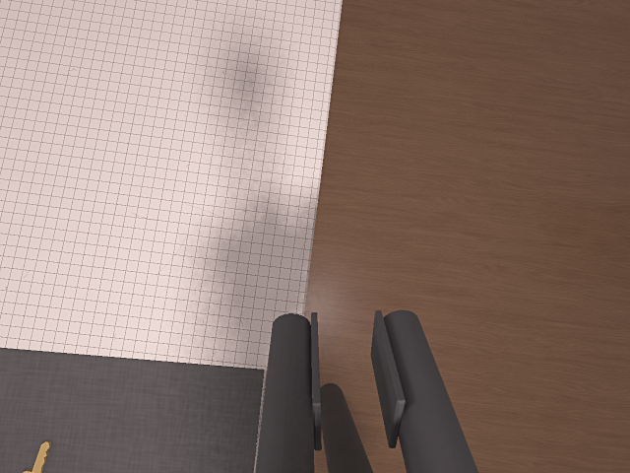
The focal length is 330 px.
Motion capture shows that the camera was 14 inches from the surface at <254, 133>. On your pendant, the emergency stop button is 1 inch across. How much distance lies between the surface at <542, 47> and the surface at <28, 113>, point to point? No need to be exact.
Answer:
74 inches
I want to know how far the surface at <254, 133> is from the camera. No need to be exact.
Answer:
14 inches
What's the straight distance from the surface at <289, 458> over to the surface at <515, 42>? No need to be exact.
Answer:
75 inches
